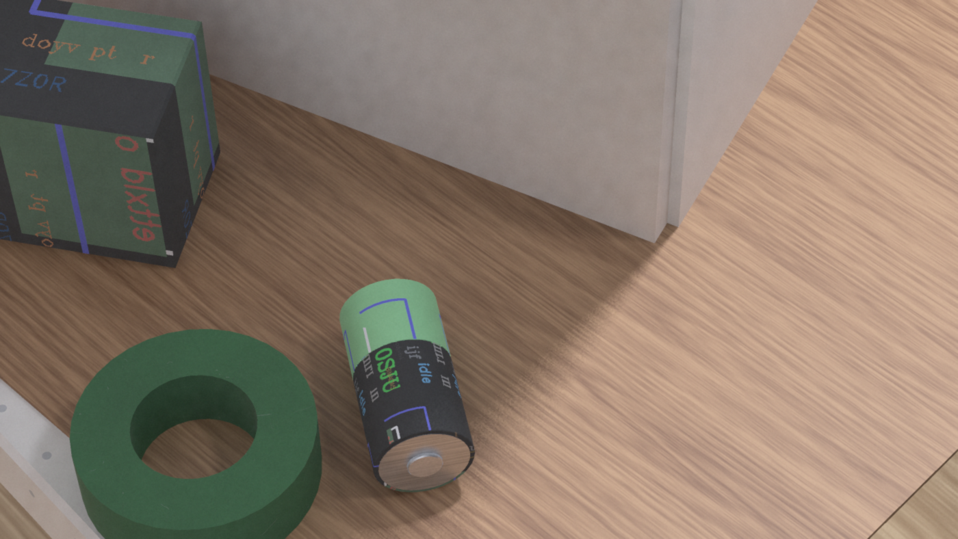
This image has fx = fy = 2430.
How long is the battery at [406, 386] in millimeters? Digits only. 56
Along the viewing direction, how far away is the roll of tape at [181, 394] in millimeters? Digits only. 623
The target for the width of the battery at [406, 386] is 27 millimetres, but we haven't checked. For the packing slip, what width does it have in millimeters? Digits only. 25
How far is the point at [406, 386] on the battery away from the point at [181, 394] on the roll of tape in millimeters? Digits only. 61
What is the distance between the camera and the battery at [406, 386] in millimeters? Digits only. 607
